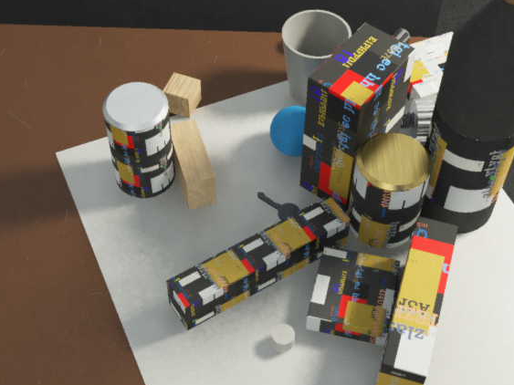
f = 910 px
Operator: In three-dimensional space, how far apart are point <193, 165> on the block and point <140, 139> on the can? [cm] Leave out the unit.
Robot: 7.7
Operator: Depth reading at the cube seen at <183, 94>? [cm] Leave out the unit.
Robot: 104.4
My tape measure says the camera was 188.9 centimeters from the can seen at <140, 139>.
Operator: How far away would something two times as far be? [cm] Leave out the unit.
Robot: 377.8
